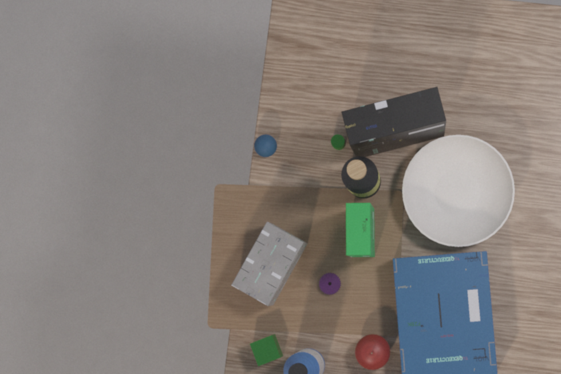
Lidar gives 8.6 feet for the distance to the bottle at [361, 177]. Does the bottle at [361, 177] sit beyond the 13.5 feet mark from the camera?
nope
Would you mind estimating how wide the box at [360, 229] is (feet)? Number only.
0.2
